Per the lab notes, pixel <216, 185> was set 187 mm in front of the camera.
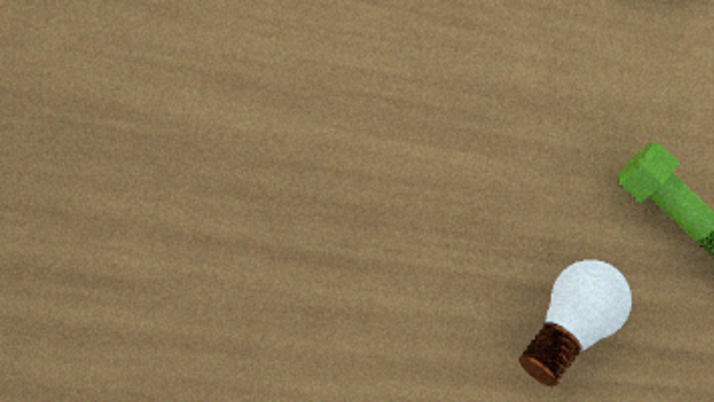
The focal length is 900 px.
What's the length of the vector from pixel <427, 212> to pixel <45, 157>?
I get 77 mm.
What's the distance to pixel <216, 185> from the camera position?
187 mm, going by the figure you gave.
